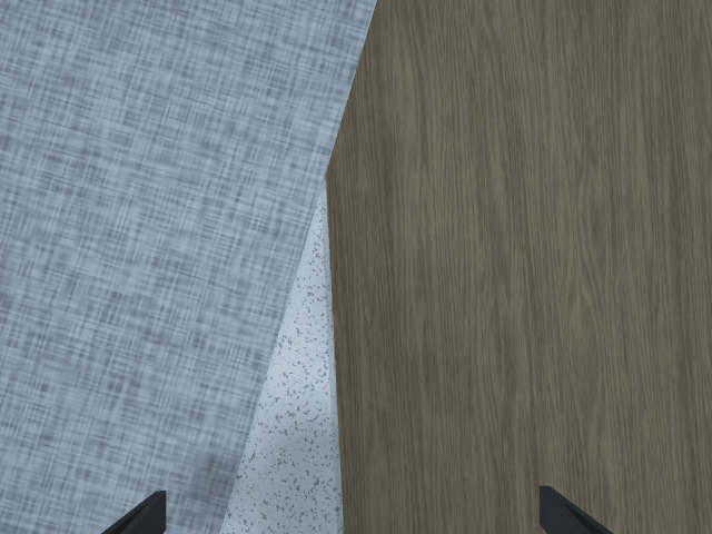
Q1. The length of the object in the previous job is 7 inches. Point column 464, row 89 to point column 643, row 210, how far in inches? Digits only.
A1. 16

